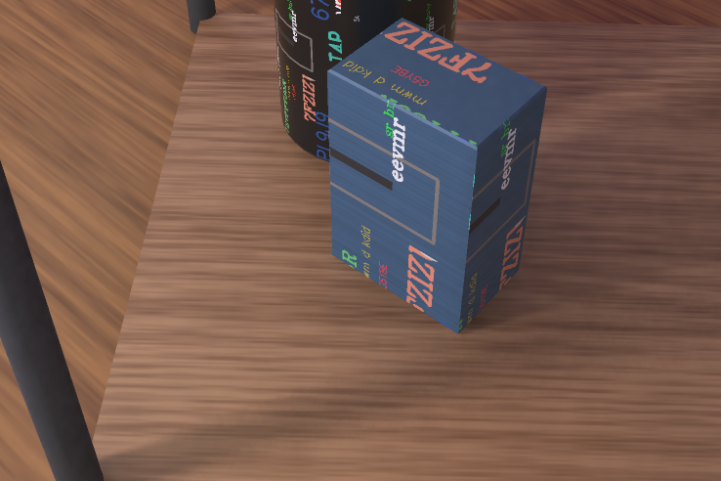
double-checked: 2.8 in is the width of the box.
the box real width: 2.8 in
